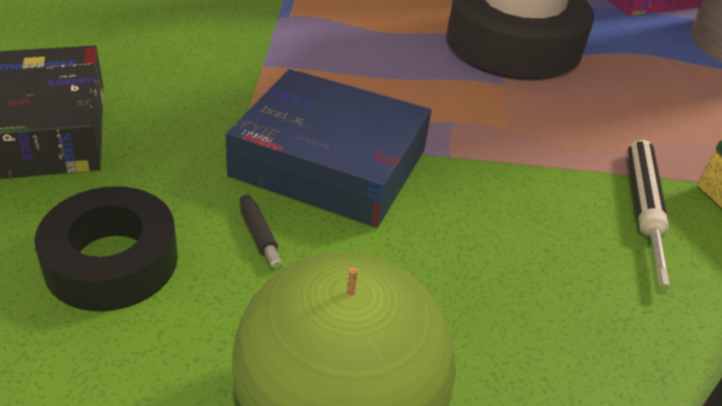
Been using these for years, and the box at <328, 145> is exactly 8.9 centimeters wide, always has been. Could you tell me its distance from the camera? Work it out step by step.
Actual span ≈ 8.9 cm (as stated)
Edges: (245, 113), (411, 170)
Span in the image = √((411 - 245)² + (170 - 113)²) = 176 px
Focal length ≈ 730 px
Distance = focal length × actual span / span in the image = 730 × 8.9 / 176 = 36.9 cm
